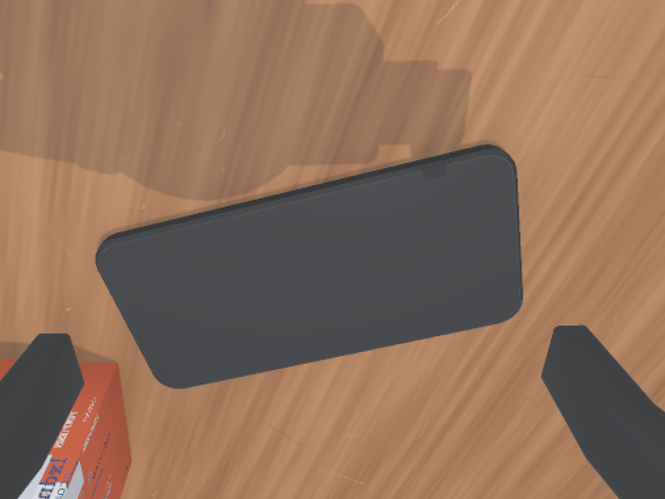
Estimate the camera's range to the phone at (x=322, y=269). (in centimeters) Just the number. 20.1
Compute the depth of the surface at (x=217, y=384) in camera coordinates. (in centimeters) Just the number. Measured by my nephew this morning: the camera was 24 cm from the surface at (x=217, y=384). 24
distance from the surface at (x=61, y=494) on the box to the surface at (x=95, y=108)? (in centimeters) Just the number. 12.9
